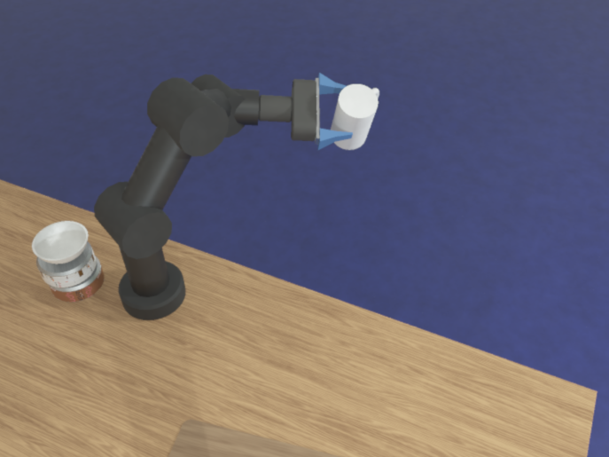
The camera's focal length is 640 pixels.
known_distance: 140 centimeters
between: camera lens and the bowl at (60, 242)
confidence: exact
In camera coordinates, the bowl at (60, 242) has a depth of 140 centimeters.
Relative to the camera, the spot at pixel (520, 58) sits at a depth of 427 centimeters.
